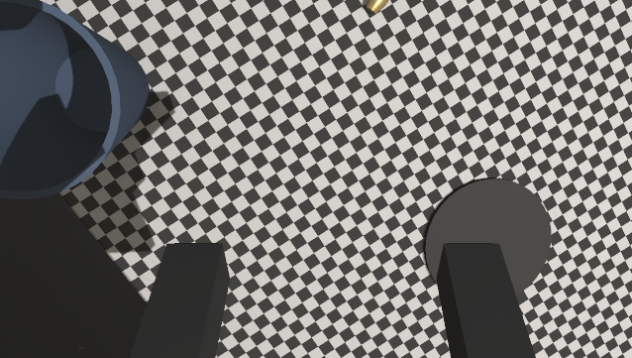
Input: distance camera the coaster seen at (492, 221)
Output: 33 cm, roughly.
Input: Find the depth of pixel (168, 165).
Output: It's 30 cm away.
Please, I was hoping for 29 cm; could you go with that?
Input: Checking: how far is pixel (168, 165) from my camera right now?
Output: It's 30 cm away.
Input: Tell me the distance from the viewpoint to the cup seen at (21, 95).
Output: 25 cm, roughly.
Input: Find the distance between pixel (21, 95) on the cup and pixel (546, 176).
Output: Estimated: 31 cm.
